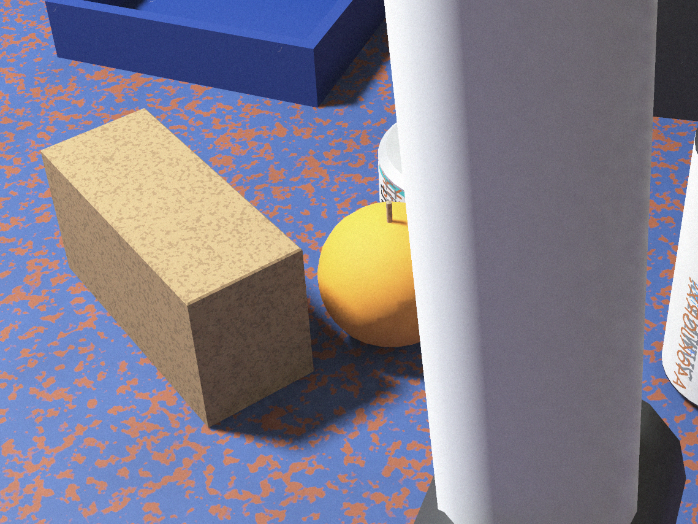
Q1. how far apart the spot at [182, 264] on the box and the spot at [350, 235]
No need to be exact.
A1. It comes to 8 centimeters.

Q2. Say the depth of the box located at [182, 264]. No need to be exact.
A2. Estimated at 52 centimeters.

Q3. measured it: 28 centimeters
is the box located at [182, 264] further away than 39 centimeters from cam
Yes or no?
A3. no

